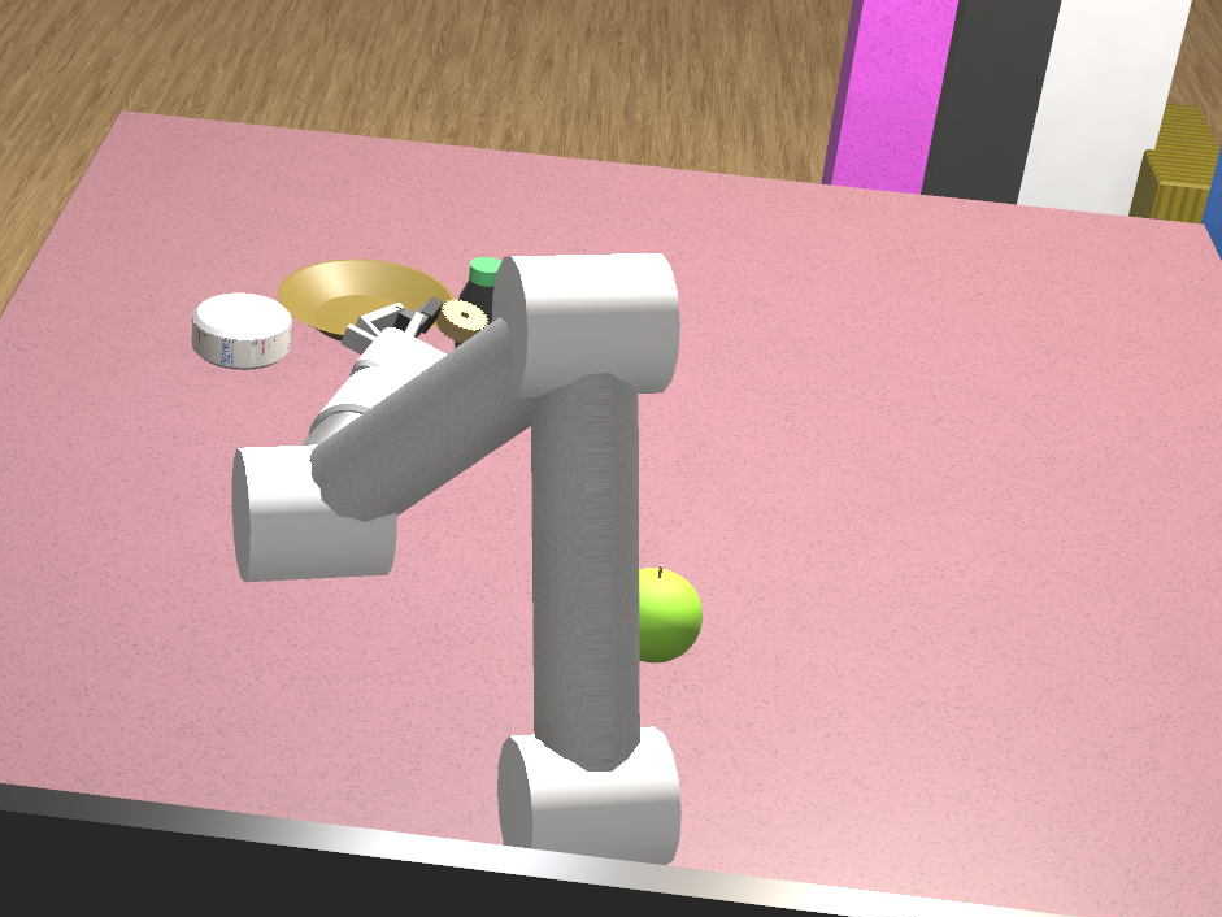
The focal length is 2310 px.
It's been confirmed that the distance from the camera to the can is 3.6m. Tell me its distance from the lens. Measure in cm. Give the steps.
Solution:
Depth: about 360.0 cm (from the question)
Answer: 360.0 cm
